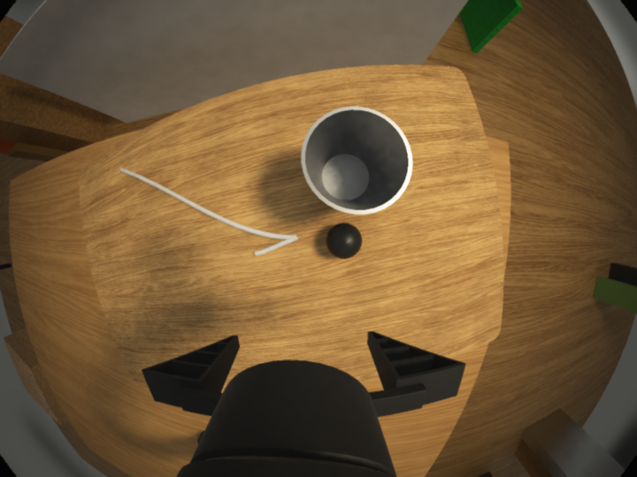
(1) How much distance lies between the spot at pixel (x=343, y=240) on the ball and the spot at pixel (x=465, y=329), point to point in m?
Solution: ~0.242 meters
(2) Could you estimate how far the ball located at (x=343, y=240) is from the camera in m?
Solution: ~0.242 meters
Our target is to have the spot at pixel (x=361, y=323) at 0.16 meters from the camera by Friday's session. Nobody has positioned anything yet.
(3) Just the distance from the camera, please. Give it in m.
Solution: ~0.293 meters
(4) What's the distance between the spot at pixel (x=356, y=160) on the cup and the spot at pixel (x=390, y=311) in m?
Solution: ~0.194 meters
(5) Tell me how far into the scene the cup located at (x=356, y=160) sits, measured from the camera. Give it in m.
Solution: ~0.268 meters
